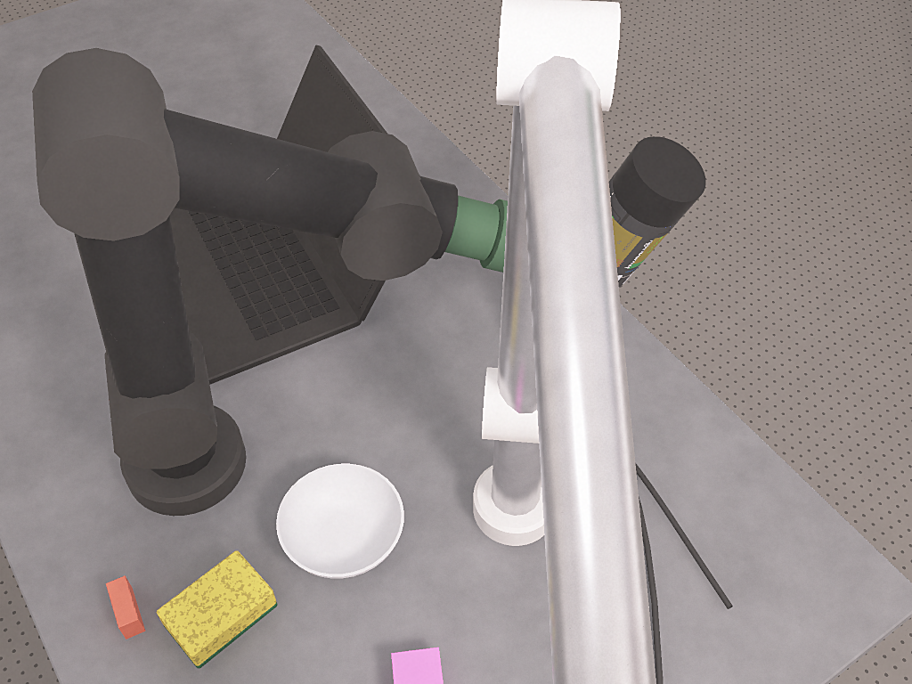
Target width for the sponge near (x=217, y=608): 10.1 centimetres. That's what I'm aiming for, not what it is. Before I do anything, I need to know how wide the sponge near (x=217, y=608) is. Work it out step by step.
Distance from the camera ≈ 95.4 cm
Edges: (196, 581), (240, 635)
Span in the image = √((240 - 196)² + (635 - 581)²) = 70 px
Focal length ≈ 980 px
True span = distance from the camera × span in the image / focal length = 95.4 × 70 / 980 = 6.8 cm
